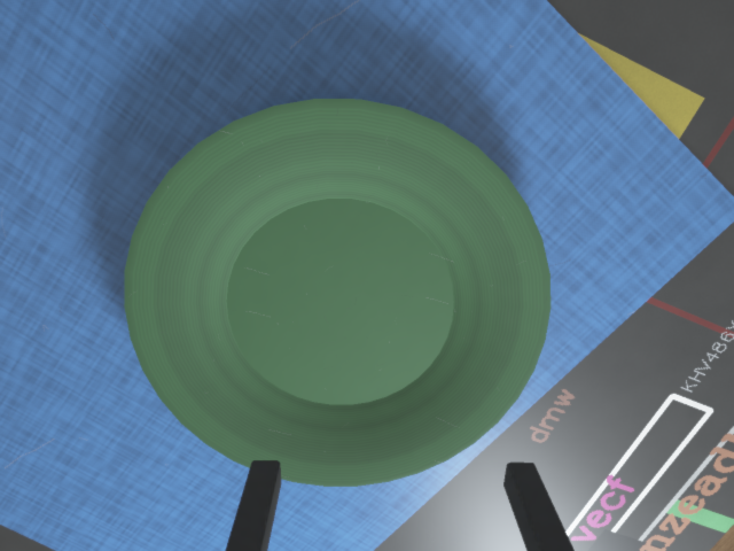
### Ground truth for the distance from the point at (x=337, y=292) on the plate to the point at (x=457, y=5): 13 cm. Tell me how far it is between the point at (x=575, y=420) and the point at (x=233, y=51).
24.9 cm

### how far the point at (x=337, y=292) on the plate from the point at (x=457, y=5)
Straight line: 13 cm.

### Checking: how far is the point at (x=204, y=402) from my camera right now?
It's 23.1 cm away.

